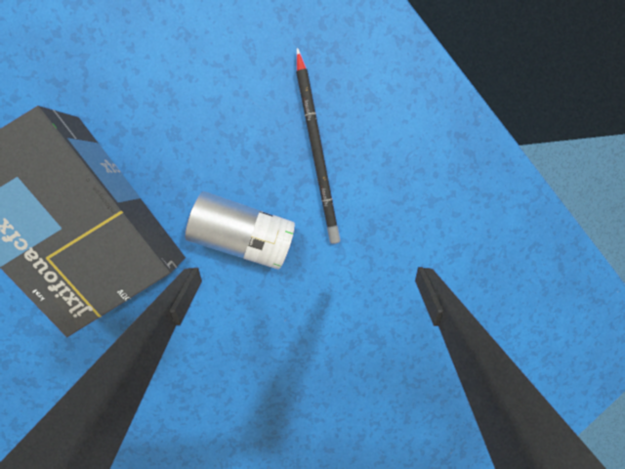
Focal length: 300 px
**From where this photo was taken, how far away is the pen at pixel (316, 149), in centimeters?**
20 centimeters.

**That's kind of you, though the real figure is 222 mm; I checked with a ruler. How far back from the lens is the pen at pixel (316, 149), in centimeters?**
22.2 centimeters.

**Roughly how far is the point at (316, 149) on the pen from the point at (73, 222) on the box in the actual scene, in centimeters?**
It comes to 16.3 centimeters.

